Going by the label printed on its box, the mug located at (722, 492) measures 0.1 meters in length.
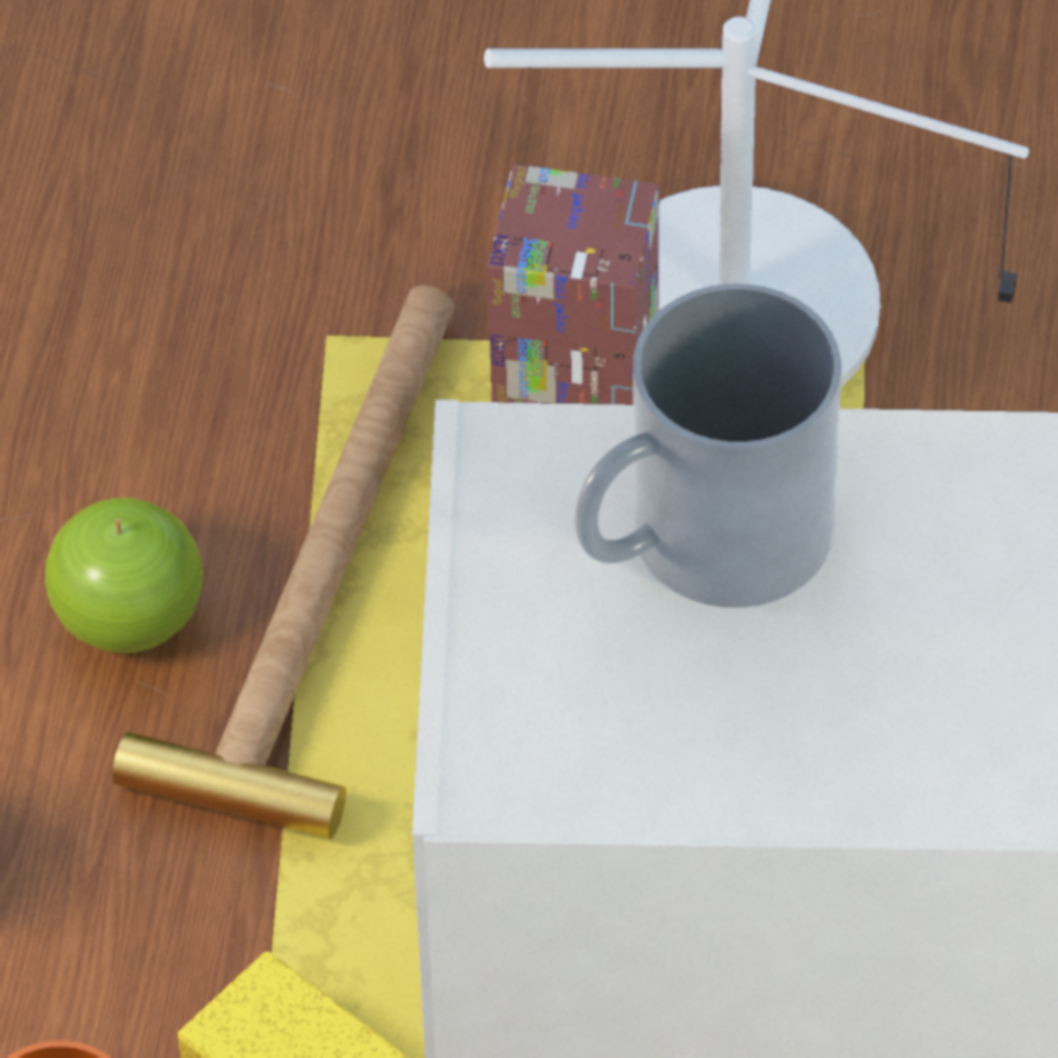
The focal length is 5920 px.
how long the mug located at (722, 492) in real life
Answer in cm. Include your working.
Real size = 10.0 cm (your figure)
So the length is 10.0 cm.
